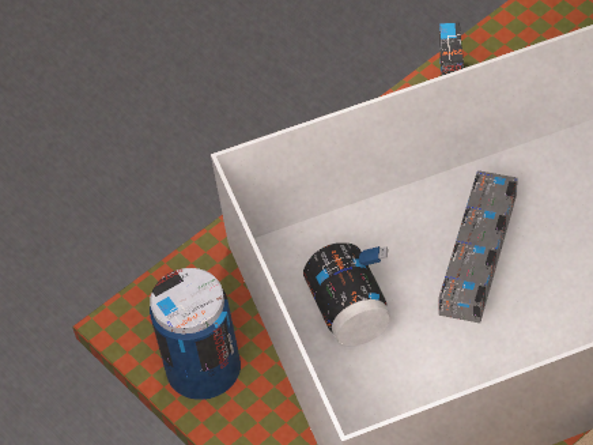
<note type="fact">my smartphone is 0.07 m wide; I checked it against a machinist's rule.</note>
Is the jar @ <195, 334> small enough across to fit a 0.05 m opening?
no
